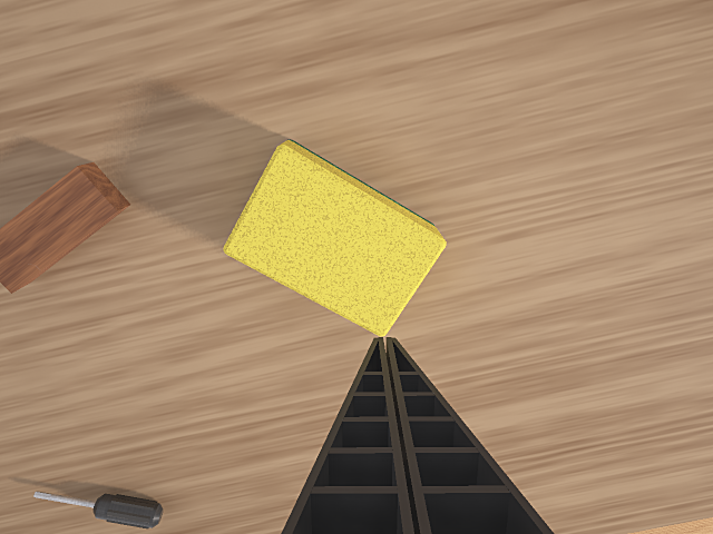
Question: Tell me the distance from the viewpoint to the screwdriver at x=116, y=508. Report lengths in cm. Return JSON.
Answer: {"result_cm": 31.6}

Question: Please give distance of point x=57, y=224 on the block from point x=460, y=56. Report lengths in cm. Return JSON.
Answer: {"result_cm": 22.1}

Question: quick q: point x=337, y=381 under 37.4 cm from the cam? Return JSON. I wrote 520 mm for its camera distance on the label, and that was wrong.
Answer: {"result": true}

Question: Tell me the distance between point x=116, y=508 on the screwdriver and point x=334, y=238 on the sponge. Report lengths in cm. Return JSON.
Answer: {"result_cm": 23.4}

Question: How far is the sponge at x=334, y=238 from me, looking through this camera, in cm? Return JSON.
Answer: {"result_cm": 23.9}

